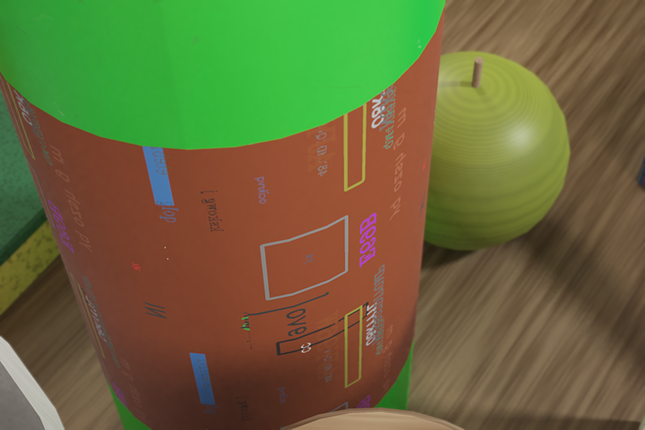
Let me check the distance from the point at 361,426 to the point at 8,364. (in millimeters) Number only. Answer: 67
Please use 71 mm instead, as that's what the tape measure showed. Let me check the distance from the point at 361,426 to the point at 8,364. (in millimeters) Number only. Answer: 71
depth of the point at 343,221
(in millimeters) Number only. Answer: 212
